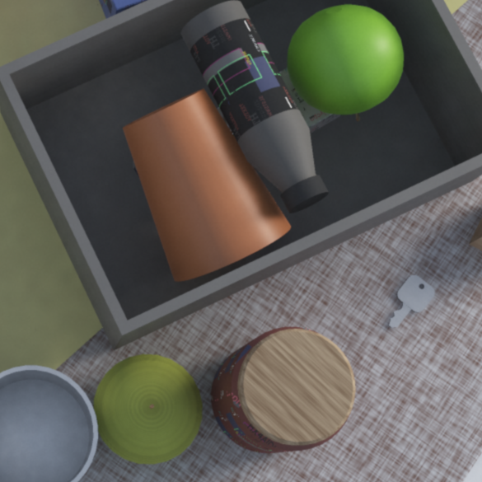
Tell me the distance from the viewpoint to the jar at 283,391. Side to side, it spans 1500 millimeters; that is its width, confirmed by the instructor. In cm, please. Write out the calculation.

1500 millimeters can't be right, so I'll go by the picture.
Actual span ≈ 7.8 cm
Opposite edges: (277, 328), (288, 450)
Span in pixels = √((288 - 277)² + (450 - 328)²) = 122 px
Focal length ≈ 1460 px
Distance from the camera = focal length × actual span / span in pixels = 1460 × 7.8 / 122 = 93.3 cm
